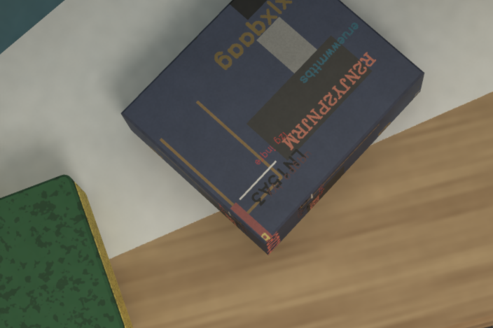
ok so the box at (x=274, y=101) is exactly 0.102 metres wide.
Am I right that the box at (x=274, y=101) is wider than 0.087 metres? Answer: Yes
